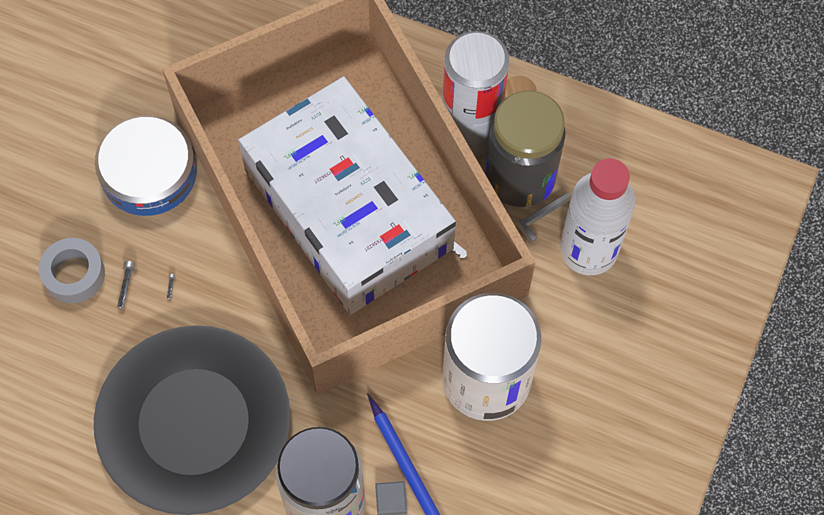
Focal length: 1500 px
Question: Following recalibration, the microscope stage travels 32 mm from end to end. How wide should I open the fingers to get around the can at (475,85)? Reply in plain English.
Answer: Looks like 51 mm.

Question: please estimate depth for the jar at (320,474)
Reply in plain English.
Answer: About 1094 mm.

